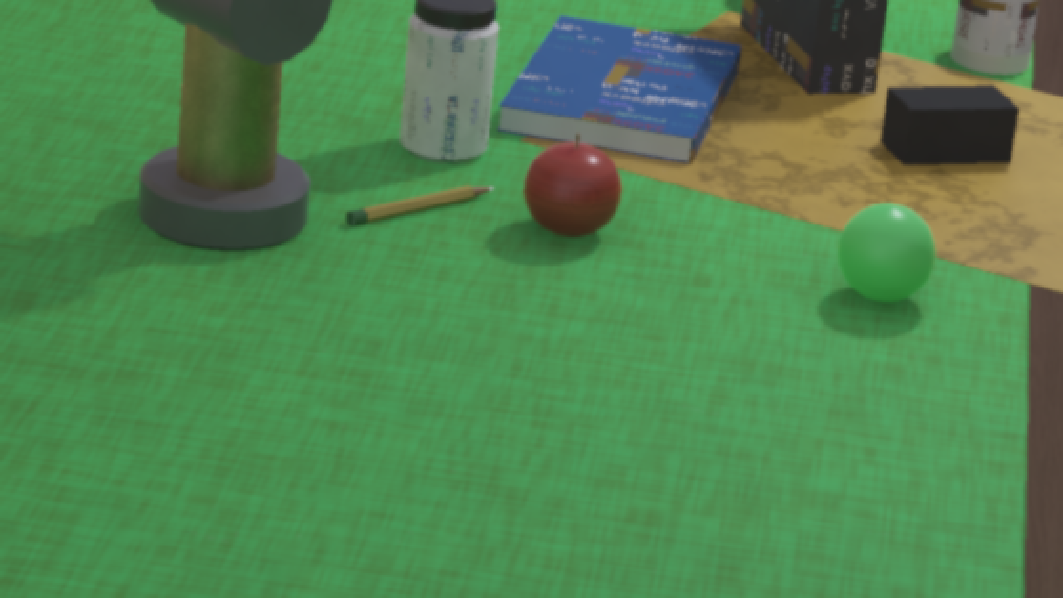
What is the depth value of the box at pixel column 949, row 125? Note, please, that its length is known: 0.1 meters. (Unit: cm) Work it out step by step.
Physical span = 10.0 cm (your figure)
Endpoints: (882, 126), (1016, 126)
Span in pixels = 1016 - 882 = 134 px
Focal length: about 3460 px
Depth = focal length * physical span / span in pixels = 3460 * 10.0 / 134 = 258.2 cm
